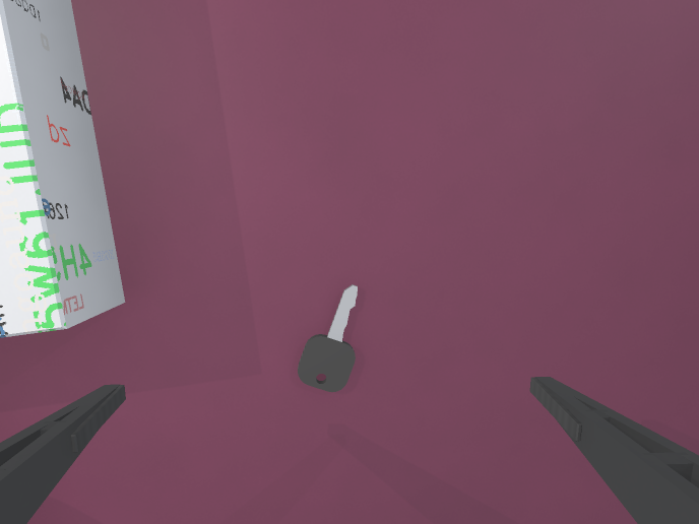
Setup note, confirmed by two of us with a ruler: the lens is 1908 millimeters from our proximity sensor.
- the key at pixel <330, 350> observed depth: 161 millimeters
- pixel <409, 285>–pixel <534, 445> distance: 83 millimeters
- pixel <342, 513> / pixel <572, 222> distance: 143 millimeters
